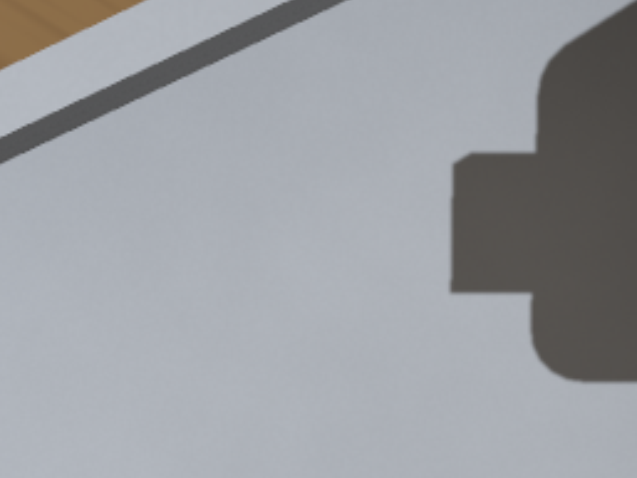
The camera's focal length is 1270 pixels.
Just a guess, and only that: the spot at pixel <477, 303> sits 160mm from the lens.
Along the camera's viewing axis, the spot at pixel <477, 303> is 196mm out.
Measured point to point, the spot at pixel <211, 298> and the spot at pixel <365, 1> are 50mm apart.
